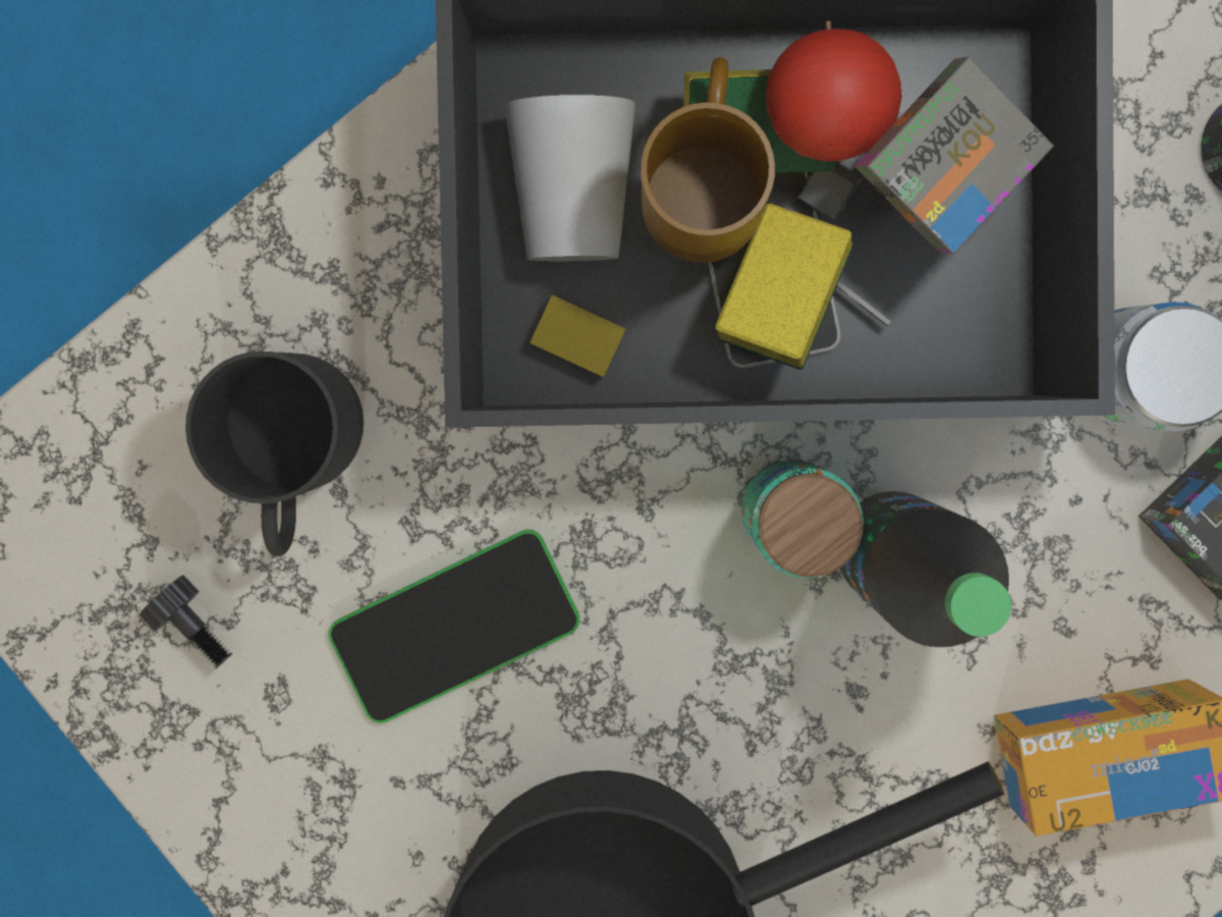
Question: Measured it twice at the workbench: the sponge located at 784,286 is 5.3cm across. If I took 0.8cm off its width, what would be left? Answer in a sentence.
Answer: Going by the figure you gave, it's 4.5cm.

